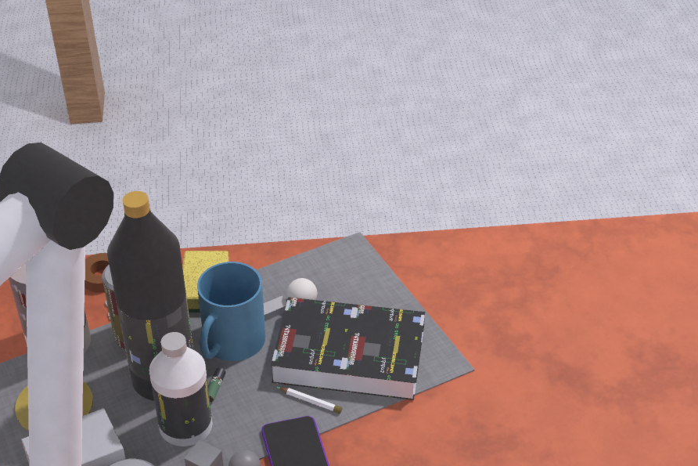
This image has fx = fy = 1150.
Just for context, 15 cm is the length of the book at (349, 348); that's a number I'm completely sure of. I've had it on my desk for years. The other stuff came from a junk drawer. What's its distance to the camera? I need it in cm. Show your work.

Actual span ≈ 15.0 cm (as stated)
Edge pixels: (278, 338), (419, 356)
Span in the image = √((419 − 278)² + (356 − 338)²) = 142 px
Depth = focal length × actual span / span in the image = 1150 × 15.0 / 142 = 121.5 cm
